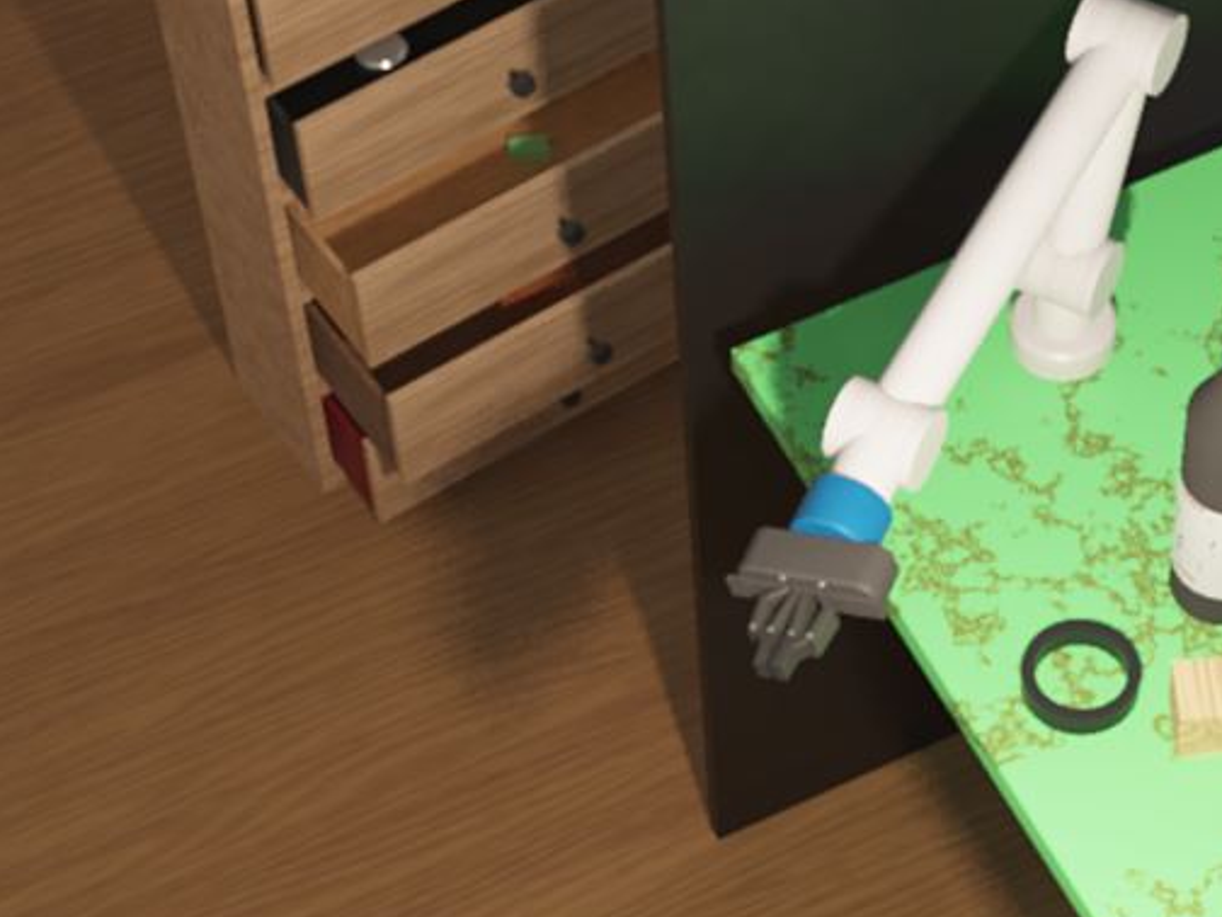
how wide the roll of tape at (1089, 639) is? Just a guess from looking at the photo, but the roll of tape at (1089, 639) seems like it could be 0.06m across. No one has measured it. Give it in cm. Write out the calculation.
Depth ~ 330.0 cm
Edges: (1021, 676), (1140, 676)
Size in pixels = 1140 - 1021 = 119 px
Focal length ~ 4080 px
Physical size = depth * size in pixels / focal length = 330.0 * 119 / 4080 = 9.6 cm
